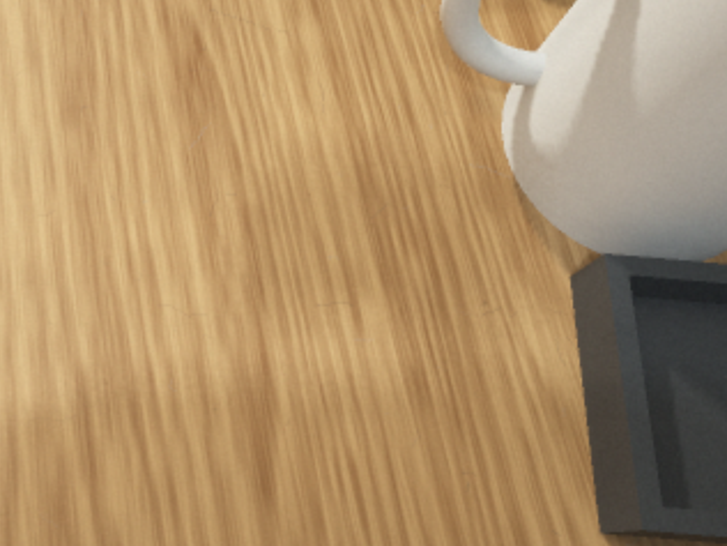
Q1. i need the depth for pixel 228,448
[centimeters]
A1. 20.2 centimetres

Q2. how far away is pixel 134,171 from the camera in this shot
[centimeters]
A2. 22.4 centimetres

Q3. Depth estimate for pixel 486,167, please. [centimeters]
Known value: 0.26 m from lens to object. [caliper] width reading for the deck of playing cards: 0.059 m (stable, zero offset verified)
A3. 26 centimetres

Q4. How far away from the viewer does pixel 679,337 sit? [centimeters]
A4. 25.2 centimetres

